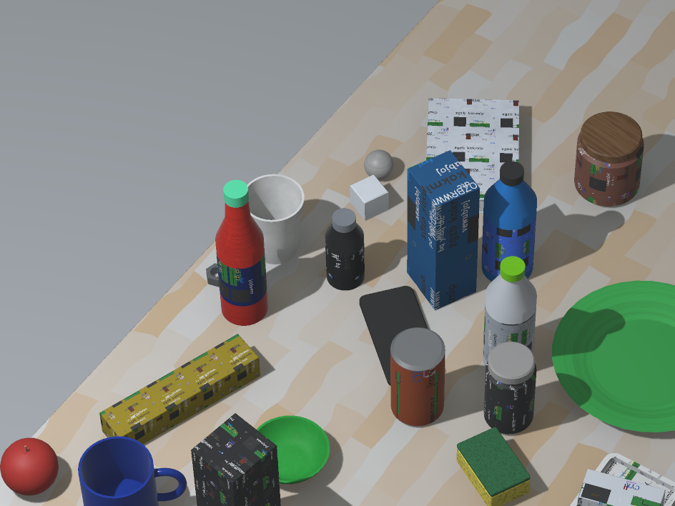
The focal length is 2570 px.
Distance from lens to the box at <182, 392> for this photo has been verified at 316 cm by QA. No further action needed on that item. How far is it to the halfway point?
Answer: 158 cm
